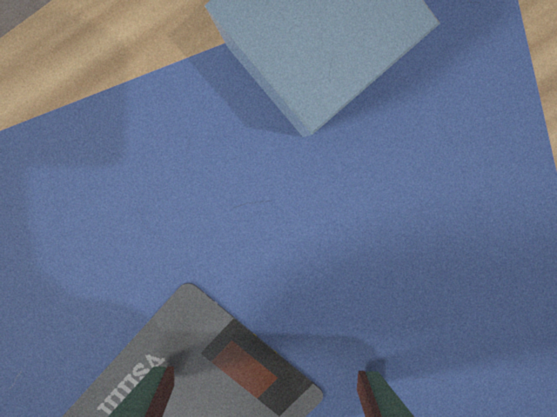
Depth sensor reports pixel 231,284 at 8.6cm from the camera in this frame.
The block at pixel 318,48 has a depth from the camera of 5.3cm.
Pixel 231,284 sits 8.6cm from the camera.
